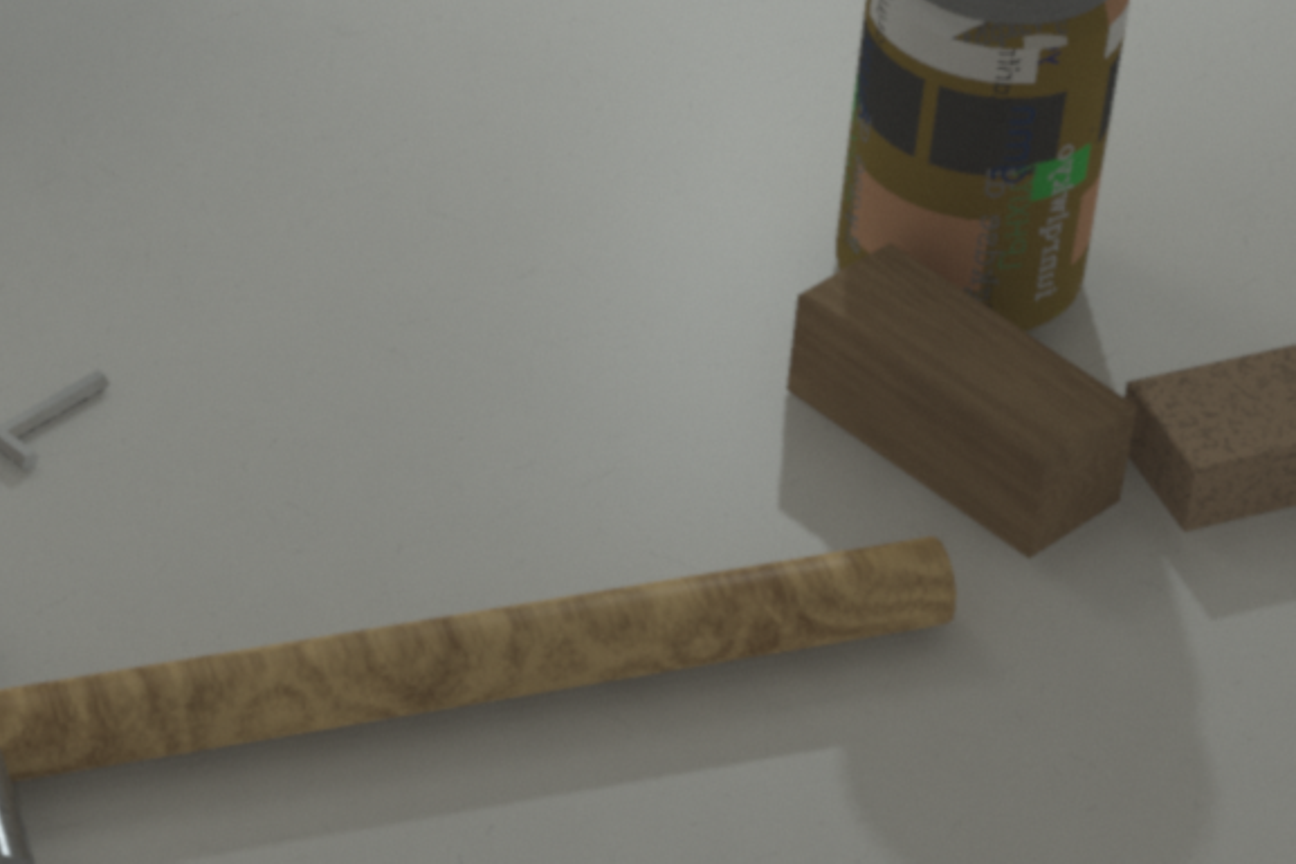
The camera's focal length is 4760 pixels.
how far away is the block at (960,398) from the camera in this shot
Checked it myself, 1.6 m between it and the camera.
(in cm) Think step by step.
Distance from the camera = 160.0 cm (given)
No estimate is needed, so the answer is 160.0 cm.
